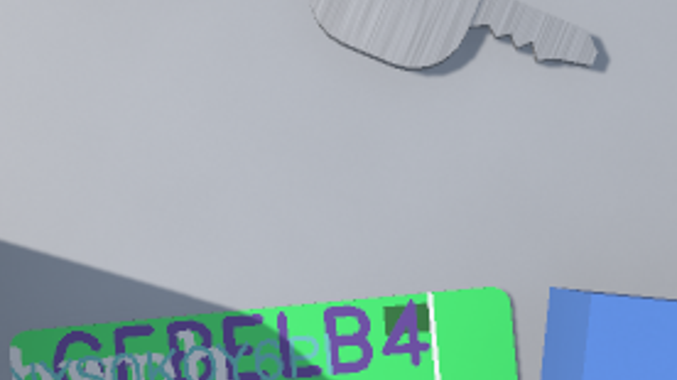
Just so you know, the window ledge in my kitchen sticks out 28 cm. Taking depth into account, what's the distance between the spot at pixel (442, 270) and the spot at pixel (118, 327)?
6 cm
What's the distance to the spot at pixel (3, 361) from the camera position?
17 cm
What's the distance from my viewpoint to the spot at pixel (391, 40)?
17 cm
